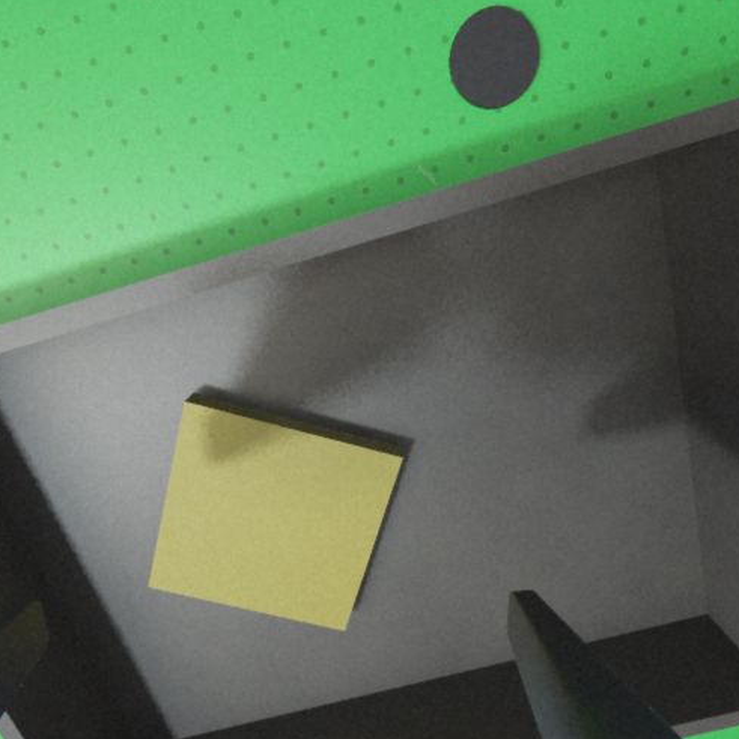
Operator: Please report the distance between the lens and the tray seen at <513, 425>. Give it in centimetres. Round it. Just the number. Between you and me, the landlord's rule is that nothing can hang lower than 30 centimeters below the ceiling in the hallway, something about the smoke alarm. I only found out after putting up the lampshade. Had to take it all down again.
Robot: 16
